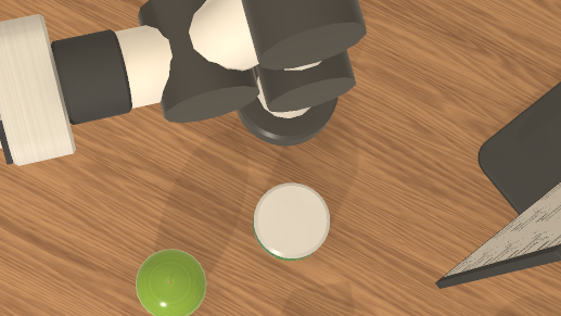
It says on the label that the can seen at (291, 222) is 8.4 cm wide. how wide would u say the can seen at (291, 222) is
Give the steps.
Actual size: about 8.4 cm, as given
Answer: 8.4 cm
